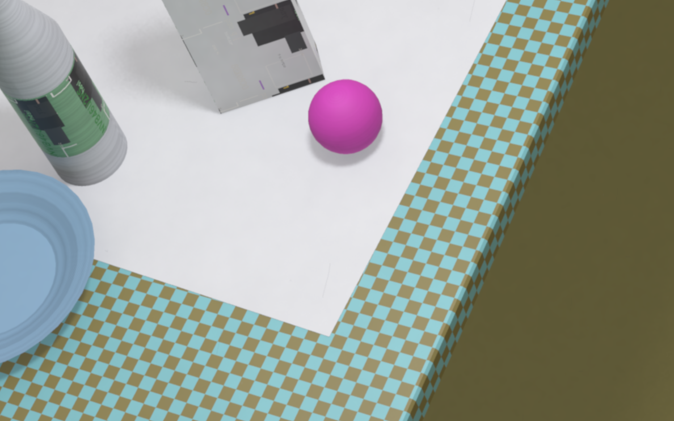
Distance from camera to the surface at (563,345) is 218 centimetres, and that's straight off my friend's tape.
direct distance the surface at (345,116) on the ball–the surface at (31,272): 27 centimetres
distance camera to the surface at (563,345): 218 centimetres
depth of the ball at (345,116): 135 centimetres
